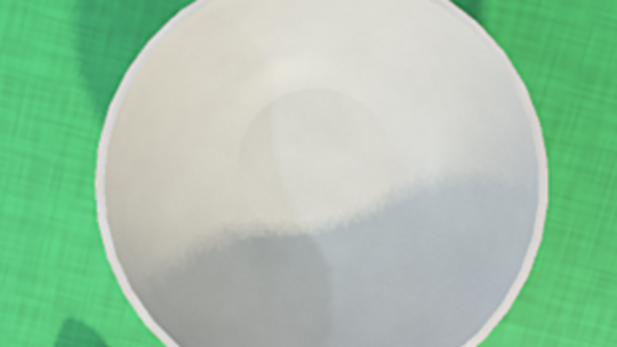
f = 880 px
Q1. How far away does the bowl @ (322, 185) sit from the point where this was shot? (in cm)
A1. 36.7cm.

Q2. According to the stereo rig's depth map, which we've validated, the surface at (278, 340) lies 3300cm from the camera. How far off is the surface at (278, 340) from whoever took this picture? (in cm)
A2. That 3300cm doesn't fit this picture. I'd estimate 35.1cm.

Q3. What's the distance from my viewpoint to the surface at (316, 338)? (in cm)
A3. 35.4cm.

